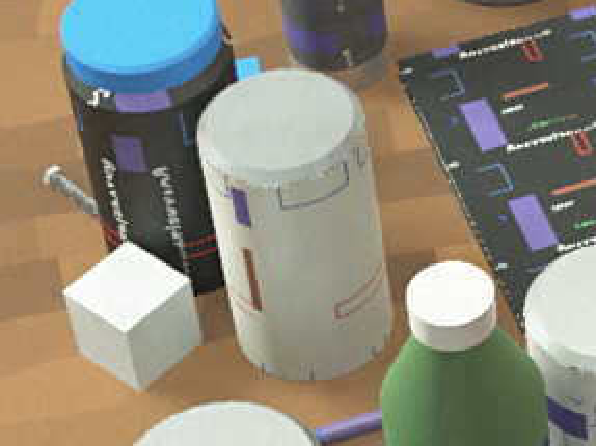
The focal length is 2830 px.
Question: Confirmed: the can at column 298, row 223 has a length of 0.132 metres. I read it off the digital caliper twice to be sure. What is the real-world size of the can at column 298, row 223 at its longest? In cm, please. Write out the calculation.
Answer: Physical span = 13.2 cm (given)
So the length is 13.2 cm.
